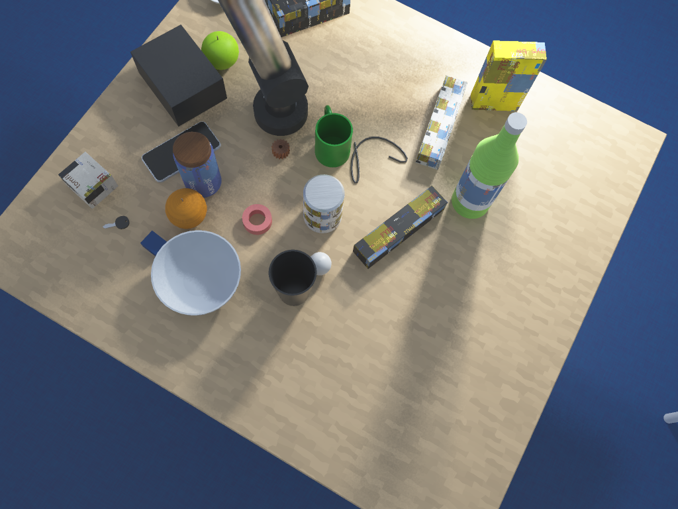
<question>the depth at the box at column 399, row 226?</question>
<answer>47.5 in.</answer>
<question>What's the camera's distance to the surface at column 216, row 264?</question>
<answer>47.2 in.</answer>
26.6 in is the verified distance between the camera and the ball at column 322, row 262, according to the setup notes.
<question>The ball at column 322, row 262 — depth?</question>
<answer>26.6 in.</answer>
